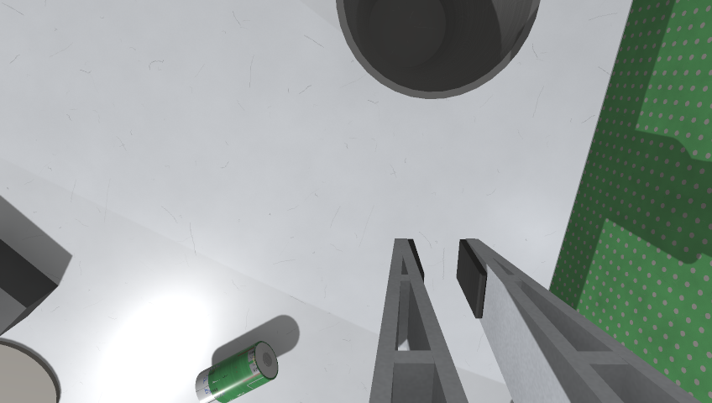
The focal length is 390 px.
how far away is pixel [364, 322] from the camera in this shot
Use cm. 33.1
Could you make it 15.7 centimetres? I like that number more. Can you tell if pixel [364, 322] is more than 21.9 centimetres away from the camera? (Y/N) Y
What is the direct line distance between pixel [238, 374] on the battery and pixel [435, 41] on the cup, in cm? 29.2
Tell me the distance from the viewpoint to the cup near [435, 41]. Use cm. 25.8
